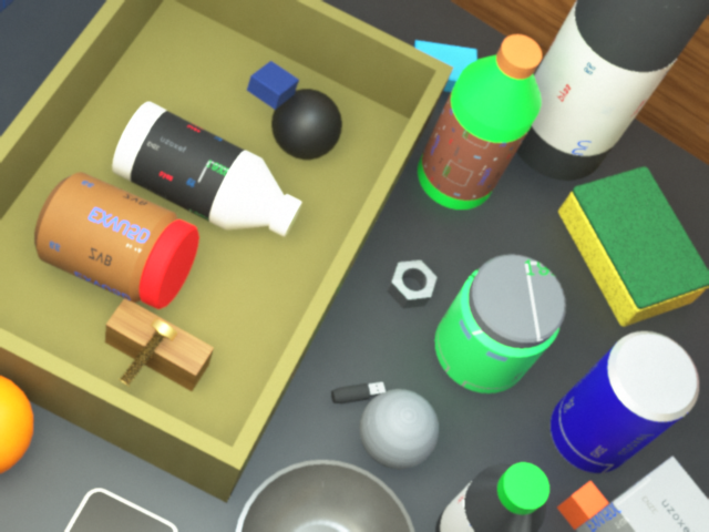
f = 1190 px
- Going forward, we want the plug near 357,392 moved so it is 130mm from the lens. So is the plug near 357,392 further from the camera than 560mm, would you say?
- yes
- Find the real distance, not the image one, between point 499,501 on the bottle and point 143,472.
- ~249mm
